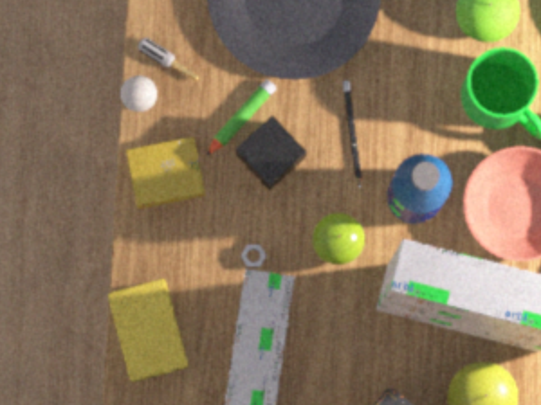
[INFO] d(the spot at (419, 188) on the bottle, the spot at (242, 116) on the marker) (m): 0.28
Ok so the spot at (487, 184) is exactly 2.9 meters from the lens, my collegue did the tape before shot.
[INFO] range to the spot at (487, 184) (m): 2.9
